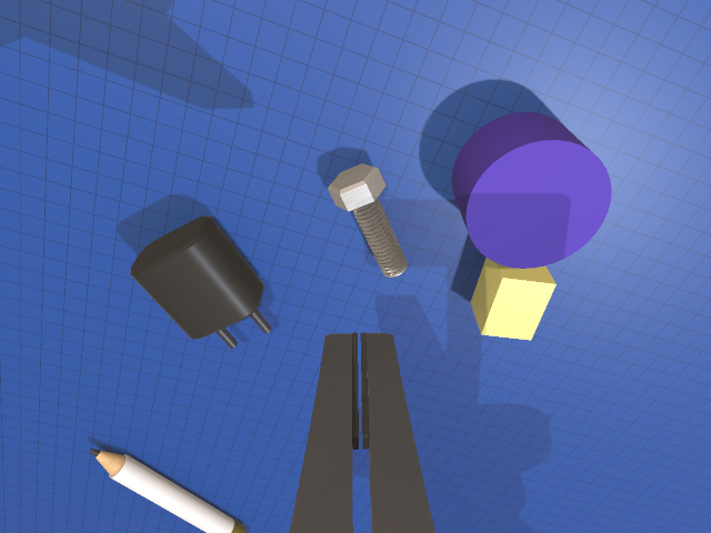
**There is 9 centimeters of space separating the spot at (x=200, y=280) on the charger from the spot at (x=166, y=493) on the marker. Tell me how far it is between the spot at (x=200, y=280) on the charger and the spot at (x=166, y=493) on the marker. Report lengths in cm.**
9

